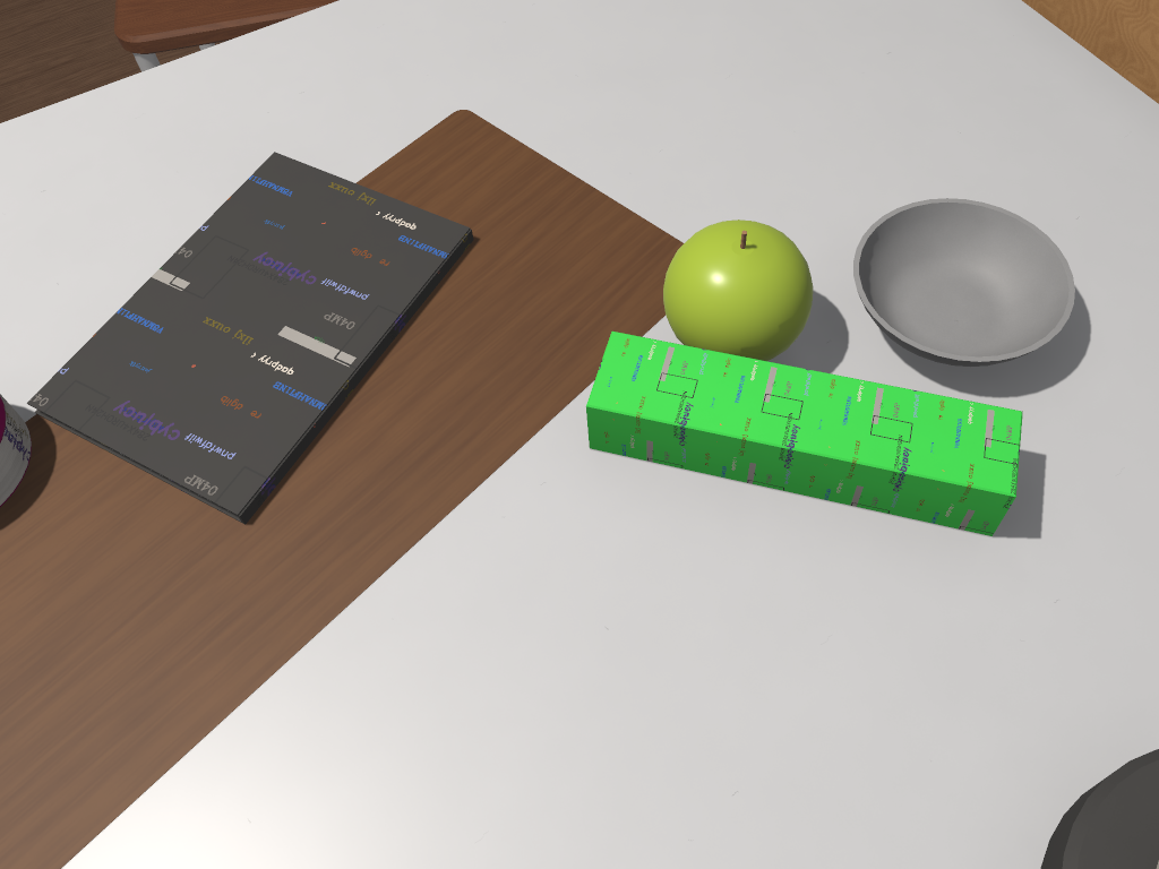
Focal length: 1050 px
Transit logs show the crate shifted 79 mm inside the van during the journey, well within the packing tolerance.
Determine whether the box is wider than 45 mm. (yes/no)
Yes.
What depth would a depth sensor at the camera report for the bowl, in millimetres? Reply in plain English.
The camera is 572 mm from the bowl.
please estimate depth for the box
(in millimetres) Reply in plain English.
Somewhere near 483 mm.
